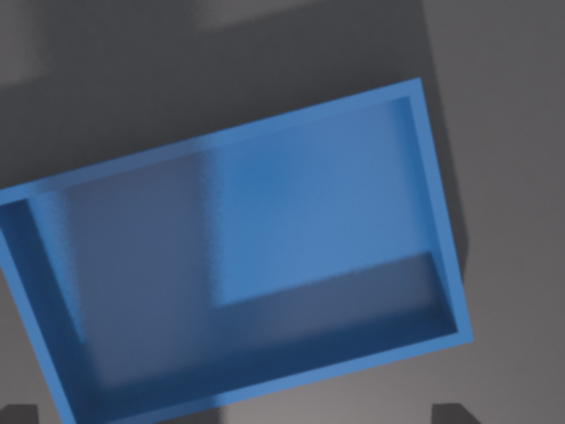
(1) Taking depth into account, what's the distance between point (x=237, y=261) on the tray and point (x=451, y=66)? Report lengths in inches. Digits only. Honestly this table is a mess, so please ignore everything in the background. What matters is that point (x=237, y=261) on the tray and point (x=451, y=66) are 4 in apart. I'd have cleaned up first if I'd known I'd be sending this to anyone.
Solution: 4
